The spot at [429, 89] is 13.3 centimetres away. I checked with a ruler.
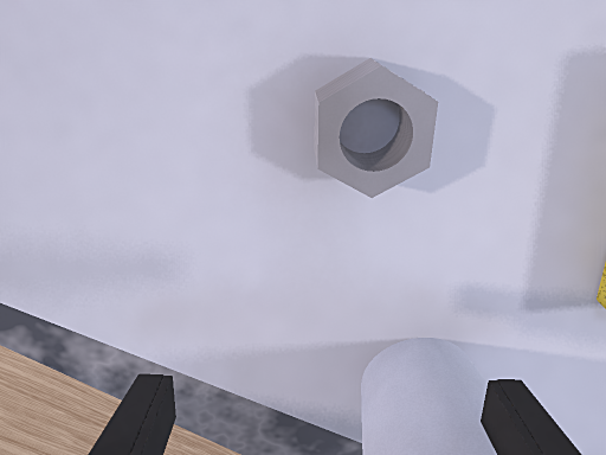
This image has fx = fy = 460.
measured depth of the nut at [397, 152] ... 13 centimetres
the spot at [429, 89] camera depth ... 13.3 centimetres
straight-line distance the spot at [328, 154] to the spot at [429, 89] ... 3.7 centimetres
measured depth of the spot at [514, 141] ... 14.1 centimetres
